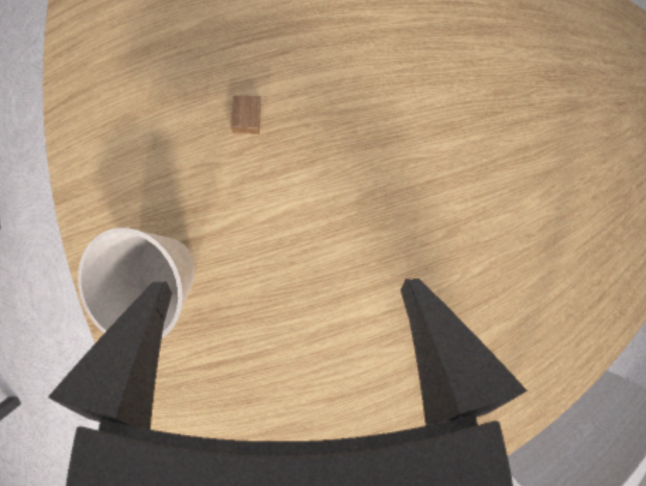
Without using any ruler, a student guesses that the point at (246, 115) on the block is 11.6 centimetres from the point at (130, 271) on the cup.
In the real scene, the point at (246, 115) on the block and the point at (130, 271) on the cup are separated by 17.3 centimetres, point to point.
